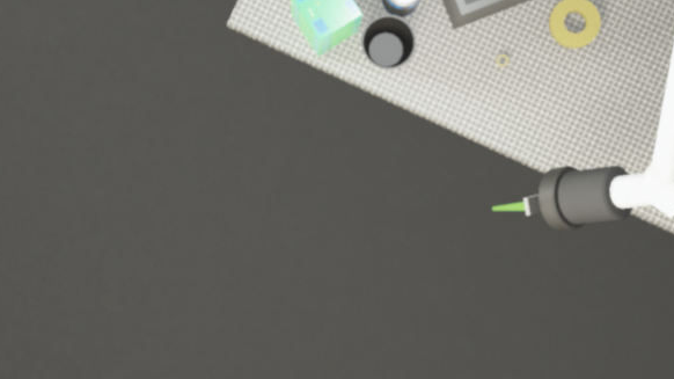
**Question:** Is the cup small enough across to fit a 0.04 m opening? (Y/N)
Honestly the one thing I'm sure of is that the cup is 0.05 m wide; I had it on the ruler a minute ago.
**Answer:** N

